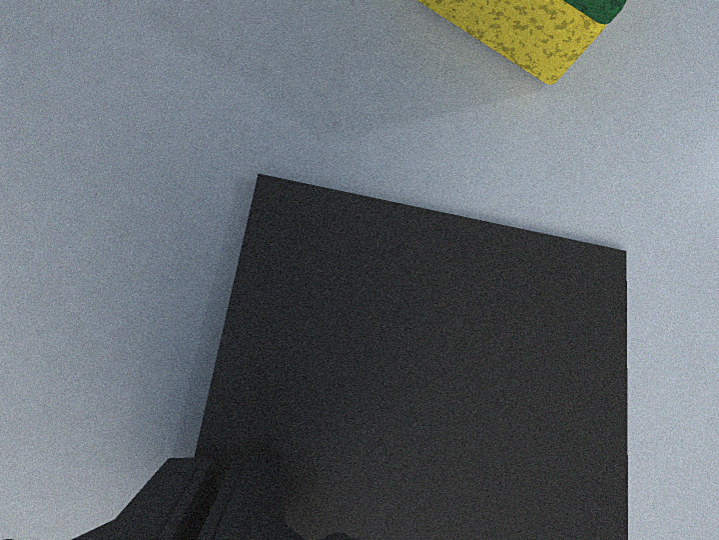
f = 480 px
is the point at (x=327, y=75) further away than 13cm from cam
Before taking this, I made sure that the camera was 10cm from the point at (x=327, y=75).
No.
